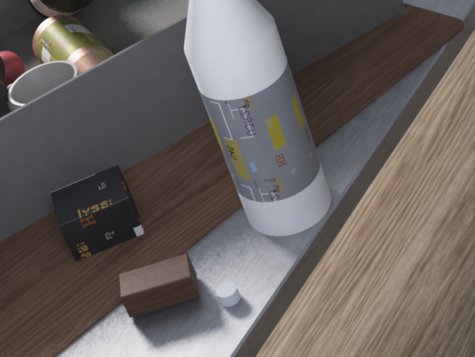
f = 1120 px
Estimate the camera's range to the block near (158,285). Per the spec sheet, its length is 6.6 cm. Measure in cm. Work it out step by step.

Actual span = 6.6 cm (from the question)
Edges: (120, 297), (196, 274)
Span in pixels = sqrt((196 - 120)**2 + (297 - 274)**2) = 79 px
Distance = focal length * actual span / span in pixels = 1120 * 6.6 / 79 = 93.6 cm
